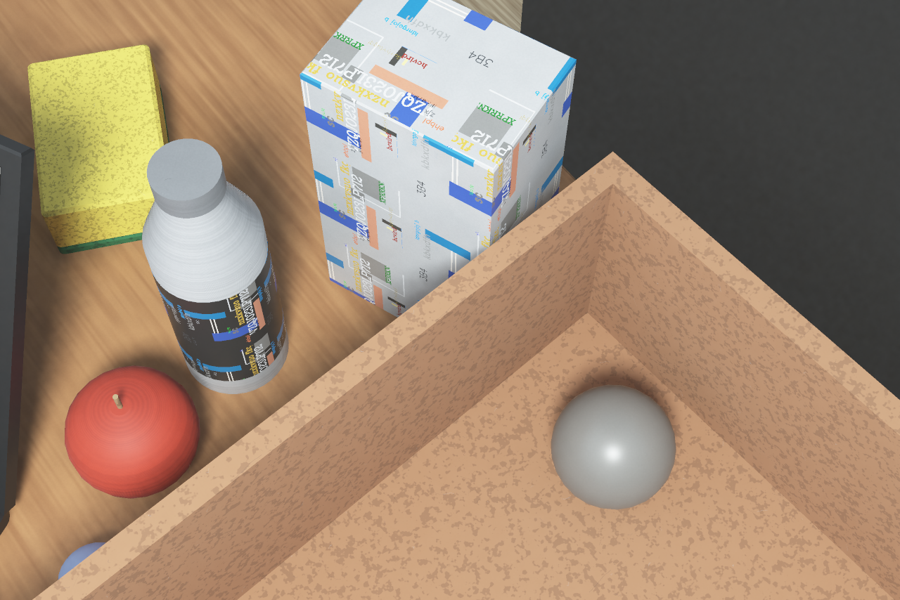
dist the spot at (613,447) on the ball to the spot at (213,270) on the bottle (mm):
188
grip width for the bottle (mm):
50
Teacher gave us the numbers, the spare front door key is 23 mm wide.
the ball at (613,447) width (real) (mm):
56
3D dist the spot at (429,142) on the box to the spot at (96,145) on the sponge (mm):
232
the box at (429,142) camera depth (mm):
534
